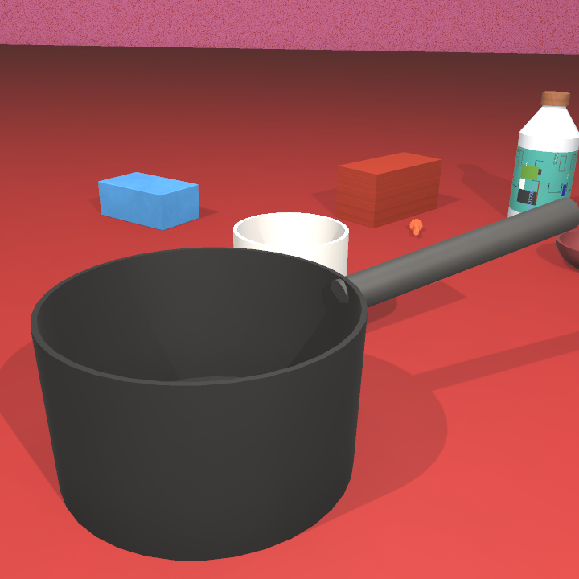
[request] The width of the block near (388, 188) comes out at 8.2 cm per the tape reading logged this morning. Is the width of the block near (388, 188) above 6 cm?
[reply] Yes.
